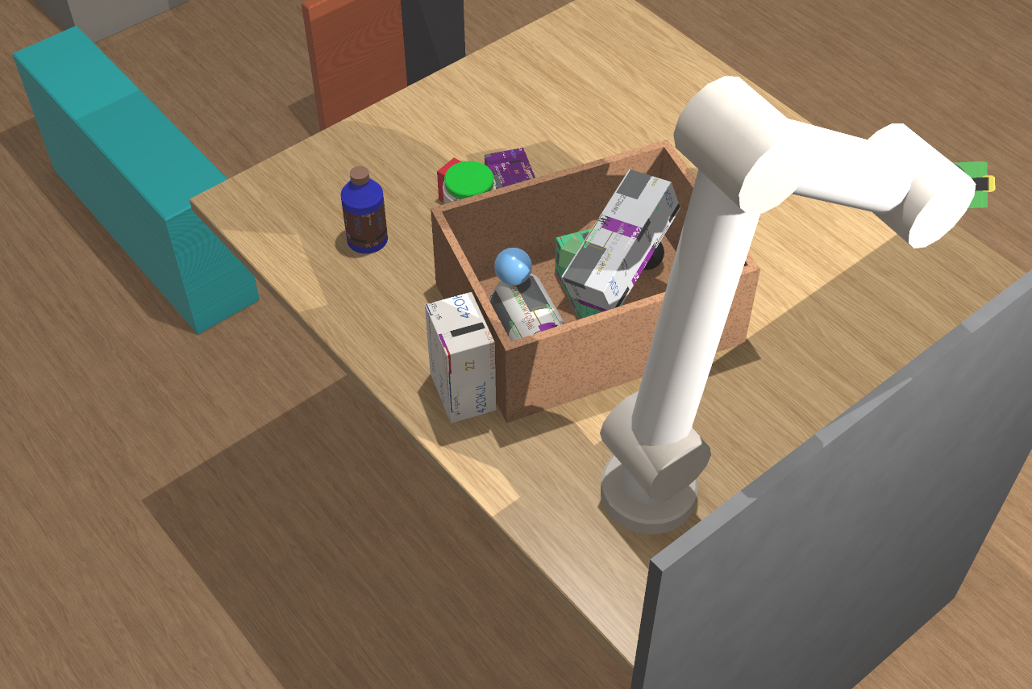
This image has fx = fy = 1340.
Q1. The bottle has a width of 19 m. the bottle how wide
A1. That 19 m doesn't fit this picture. I'd estimate 0.07 m.

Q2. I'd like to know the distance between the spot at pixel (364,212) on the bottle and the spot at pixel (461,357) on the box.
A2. around 0.38 m

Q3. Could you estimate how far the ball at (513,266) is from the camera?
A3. around 2 m

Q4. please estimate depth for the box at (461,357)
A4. around 1.87 m

